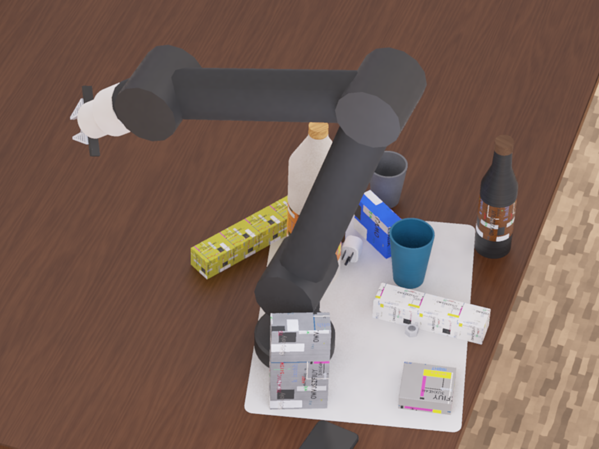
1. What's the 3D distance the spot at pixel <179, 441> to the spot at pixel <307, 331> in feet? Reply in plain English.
Measured point to point, the spot at pixel <179, 441> and the spot at pixel <307, 331> are 0.9 ft apart.
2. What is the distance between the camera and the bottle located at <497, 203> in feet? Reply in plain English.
Measured from the camera, the bottle located at <497, 203> is 12.4 ft away.
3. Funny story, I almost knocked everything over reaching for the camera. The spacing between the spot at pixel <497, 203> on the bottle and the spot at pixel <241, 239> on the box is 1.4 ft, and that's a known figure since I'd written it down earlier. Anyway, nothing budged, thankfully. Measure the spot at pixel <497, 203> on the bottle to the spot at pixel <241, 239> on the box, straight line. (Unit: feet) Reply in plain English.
The segment joining the spot at pixel <497, 203> on the bottle and the spot at pixel <241, 239> on the box has a length of 1.4 ft.
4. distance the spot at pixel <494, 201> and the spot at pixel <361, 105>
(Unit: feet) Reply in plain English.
A straight line from the spot at pixel <494, 201> to the spot at pixel <361, 105> would be 2 ft long.
